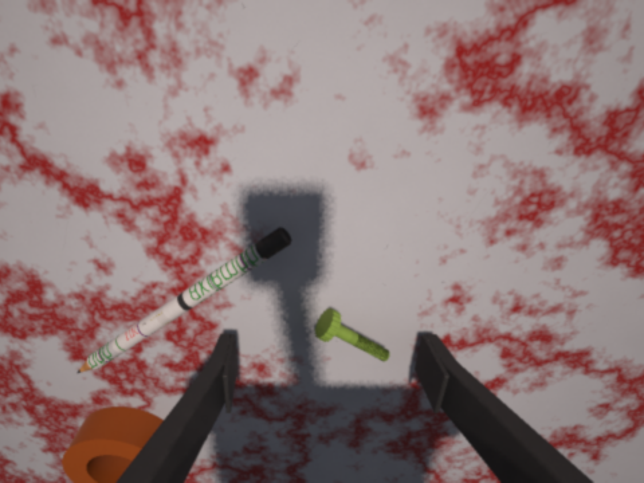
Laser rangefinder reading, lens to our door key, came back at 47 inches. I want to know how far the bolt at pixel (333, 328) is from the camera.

5.7 inches

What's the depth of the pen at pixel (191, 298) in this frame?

5.5 inches

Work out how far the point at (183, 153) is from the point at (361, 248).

3.1 inches

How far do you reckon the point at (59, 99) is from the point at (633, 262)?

9 inches

